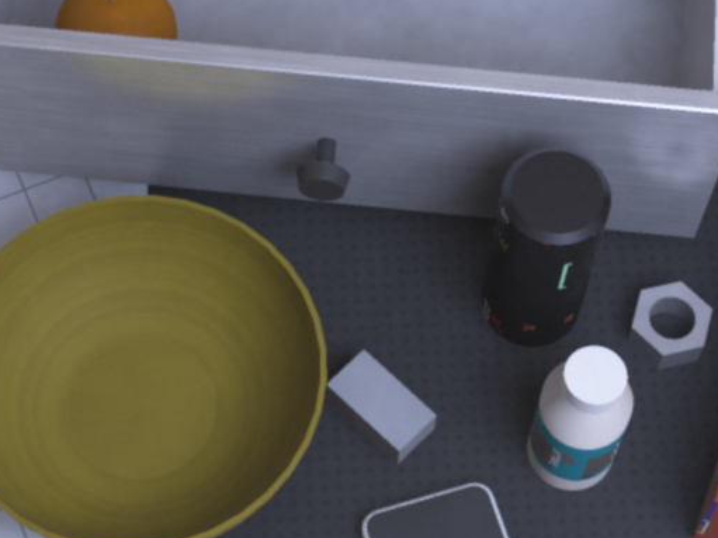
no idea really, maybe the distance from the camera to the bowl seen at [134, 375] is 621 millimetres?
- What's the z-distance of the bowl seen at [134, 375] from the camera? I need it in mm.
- 1094 millimetres
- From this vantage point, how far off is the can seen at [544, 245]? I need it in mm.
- 994 millimetres
